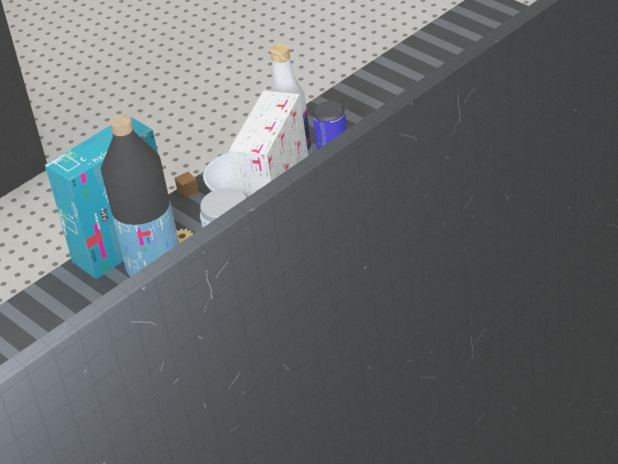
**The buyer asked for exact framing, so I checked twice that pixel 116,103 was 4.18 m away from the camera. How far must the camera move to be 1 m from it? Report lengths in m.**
3.18 m

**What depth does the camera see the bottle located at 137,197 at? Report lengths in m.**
2.14 m

